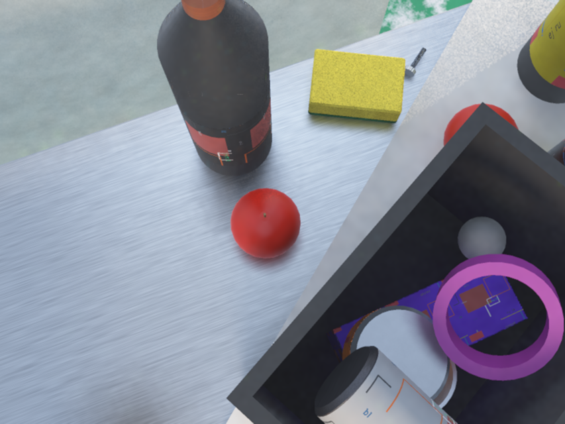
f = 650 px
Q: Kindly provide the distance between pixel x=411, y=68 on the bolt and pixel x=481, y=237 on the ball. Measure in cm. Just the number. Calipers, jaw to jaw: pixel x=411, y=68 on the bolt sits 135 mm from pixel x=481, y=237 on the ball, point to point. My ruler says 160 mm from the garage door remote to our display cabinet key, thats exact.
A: 13.5
